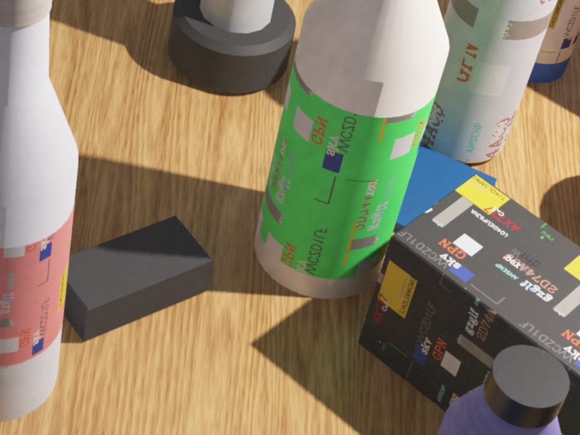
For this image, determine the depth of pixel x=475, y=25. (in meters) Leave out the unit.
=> 0.795
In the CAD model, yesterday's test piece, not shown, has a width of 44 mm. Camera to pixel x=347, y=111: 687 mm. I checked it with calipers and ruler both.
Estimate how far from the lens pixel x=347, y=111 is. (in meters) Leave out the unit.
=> 0.687
